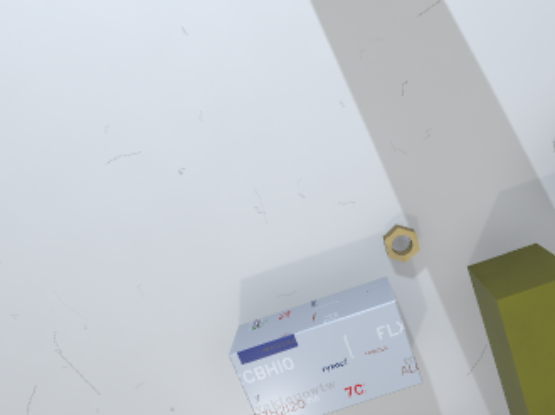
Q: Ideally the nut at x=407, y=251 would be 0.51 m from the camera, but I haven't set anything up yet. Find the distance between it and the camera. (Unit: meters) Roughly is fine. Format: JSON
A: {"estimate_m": 0.34}
